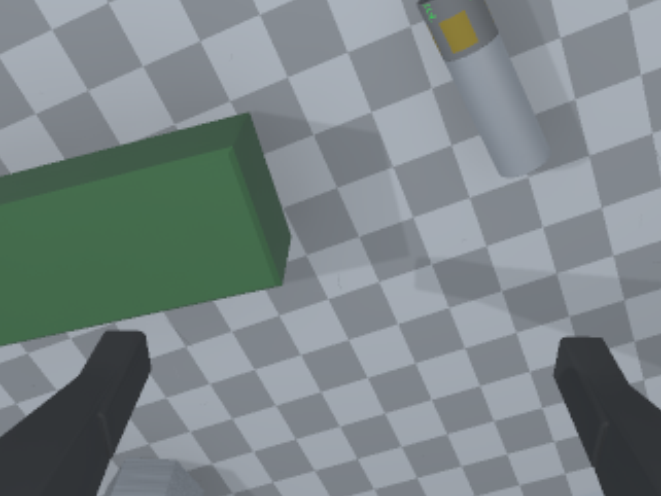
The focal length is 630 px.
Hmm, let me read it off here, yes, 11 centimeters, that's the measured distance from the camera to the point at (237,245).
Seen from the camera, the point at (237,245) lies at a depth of 11 centimeters.
